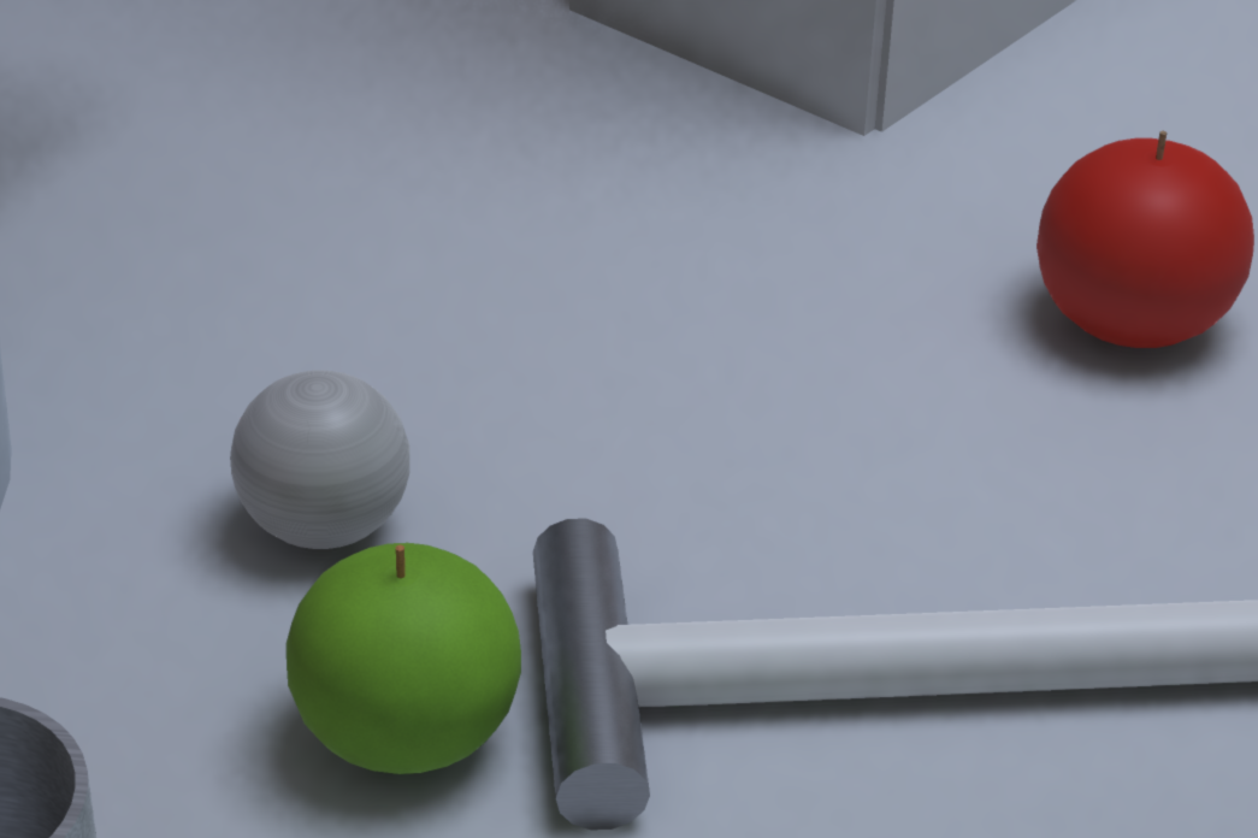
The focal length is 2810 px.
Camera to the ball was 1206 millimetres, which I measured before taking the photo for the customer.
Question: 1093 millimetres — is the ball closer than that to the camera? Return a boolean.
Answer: False

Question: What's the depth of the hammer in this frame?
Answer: 1171 millimetres from the camera.

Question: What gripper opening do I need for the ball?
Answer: 77 millimetres wide.

